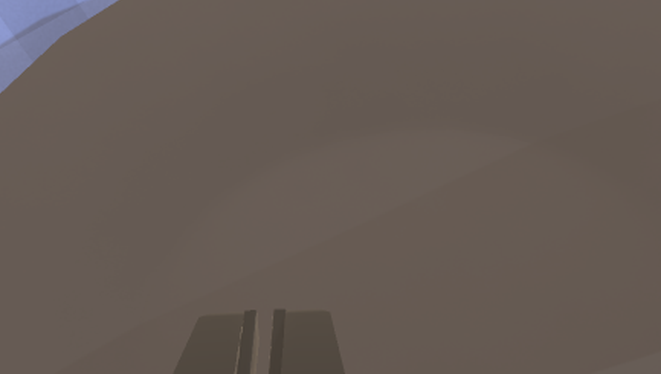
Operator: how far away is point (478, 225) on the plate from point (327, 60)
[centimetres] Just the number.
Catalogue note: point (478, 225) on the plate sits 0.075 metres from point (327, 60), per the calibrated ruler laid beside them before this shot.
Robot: 7.5
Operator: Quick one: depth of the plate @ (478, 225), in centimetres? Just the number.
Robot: 30.8
